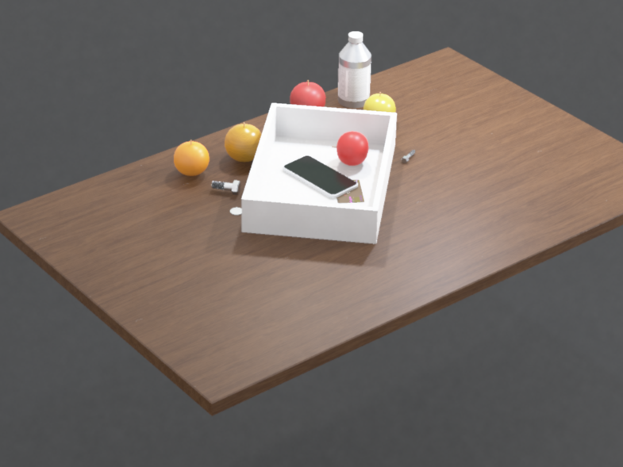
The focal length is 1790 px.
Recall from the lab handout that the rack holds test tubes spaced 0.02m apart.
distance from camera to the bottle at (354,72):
3.82m
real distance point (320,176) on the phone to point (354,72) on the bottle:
0.32m
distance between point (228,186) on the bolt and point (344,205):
0.28m
